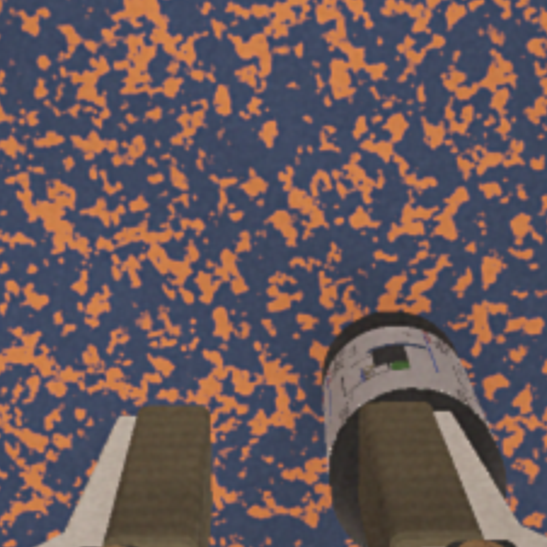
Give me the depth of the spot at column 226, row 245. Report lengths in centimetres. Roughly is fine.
Around 33cm.

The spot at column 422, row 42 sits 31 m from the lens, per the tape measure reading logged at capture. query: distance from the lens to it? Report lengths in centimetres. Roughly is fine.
31 m can't be right. It looks like about 31cm.

